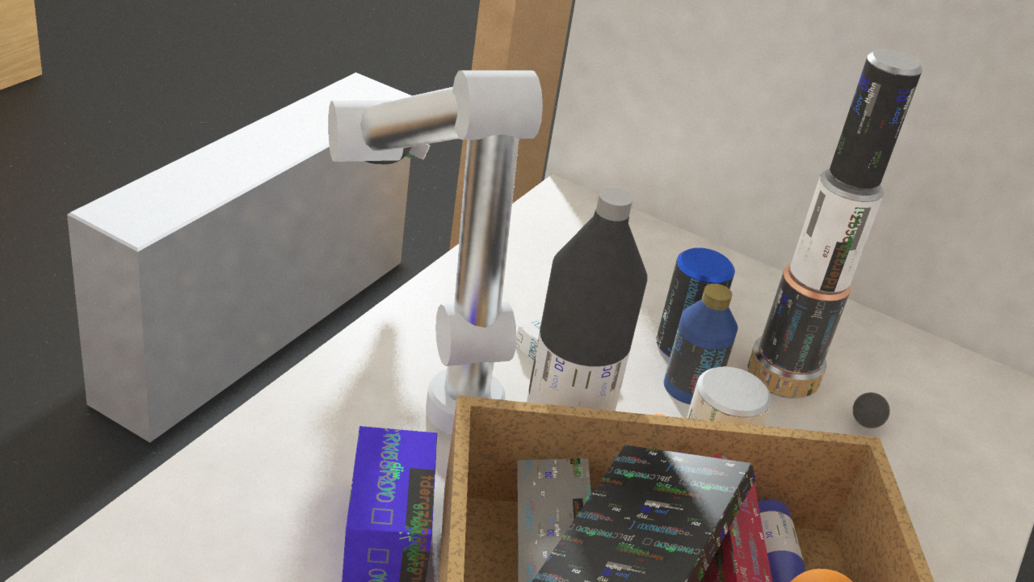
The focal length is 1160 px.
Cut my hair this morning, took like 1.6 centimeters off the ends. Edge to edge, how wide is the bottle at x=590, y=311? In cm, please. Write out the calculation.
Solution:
Distance from the camera ≈ 104.7 cm
Endpoints: (546, 290), (639, 307)
Apparent size = √((639 − 546)² + (307 − 290)²) = 95 px
Real size = distance from the camera × apparent size ÷ focal length = 104.7 × 95 ÷ 1160 = 8.6 cm
